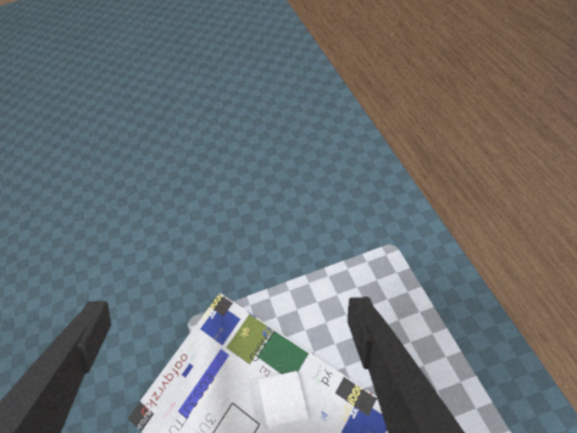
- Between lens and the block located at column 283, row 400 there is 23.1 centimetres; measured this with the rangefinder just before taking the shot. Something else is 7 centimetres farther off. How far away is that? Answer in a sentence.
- Going by the figure you gave, it's 30.1 centimetres.
